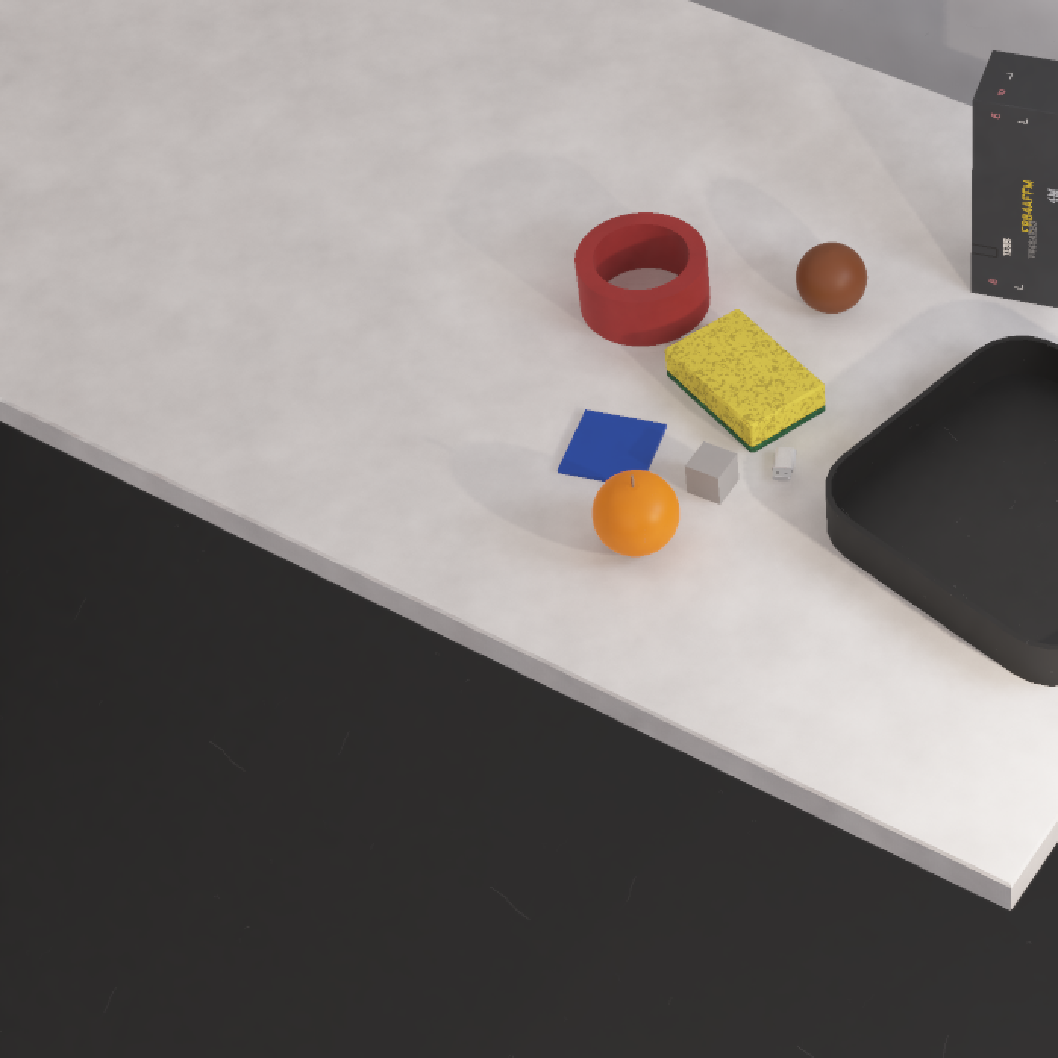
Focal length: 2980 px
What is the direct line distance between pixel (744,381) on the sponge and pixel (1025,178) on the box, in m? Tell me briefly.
It comes to 0.26 m.
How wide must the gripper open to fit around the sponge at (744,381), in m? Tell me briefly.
It measures about 0.08 m.
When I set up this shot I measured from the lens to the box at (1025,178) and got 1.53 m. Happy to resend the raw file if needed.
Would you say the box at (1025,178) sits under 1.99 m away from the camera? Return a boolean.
True
